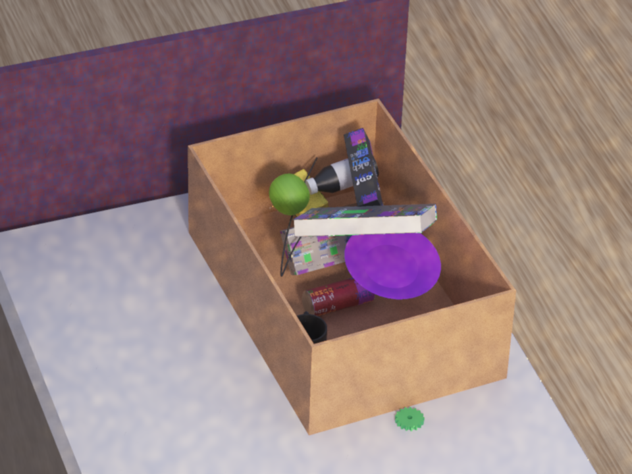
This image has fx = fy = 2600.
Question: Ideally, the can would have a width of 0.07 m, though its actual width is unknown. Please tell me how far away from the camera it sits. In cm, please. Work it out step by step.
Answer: Real span ≈ 5.2 cm
Opposite edges: (334, 282), (341, 309)
Span in the image = sqrt((341 - 334)^2 + (309 - 282)^2) = 28 px
Distance = focal length * real span / span in the image = 2600 * 5.2 / 28 = 482.9 cm
